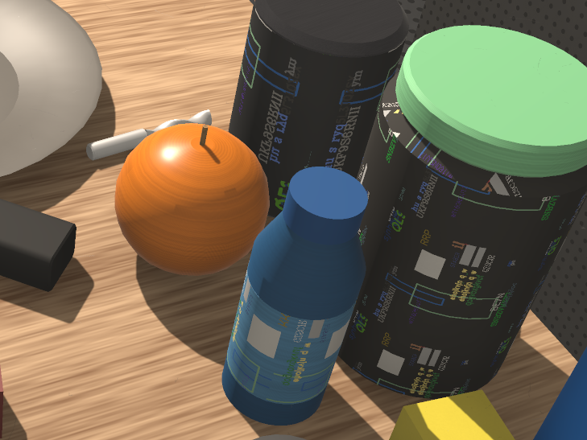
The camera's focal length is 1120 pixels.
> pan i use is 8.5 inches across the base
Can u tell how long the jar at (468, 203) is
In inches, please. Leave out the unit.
6.4
